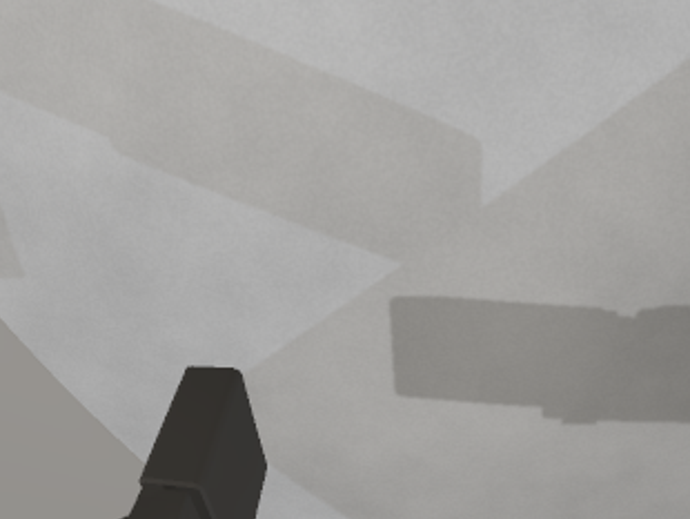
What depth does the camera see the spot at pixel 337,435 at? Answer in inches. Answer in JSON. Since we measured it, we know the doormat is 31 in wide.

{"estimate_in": 5.6}

